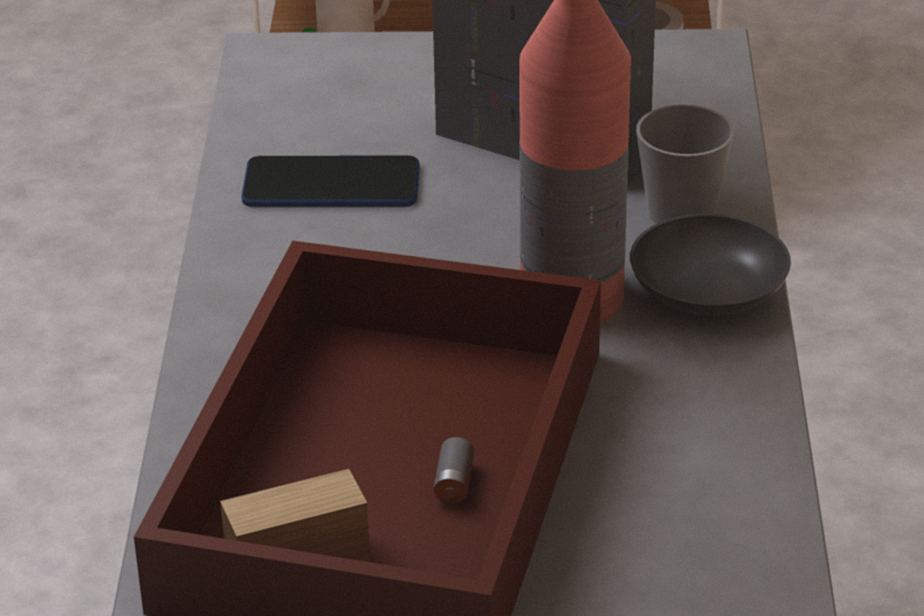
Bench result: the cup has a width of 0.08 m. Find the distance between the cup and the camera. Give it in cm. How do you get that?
True size ≈ 8.0 cm, as given
Opposite edges: (641, 167), (728, 155)
Apparent size = √((728 - 641)² + (167 - 155)²) = 88 px
Focal length ≈ 2430 px
Distance = focal length × true size / apparent size = 2430 × 8.0 / 88 = 220.9 cm
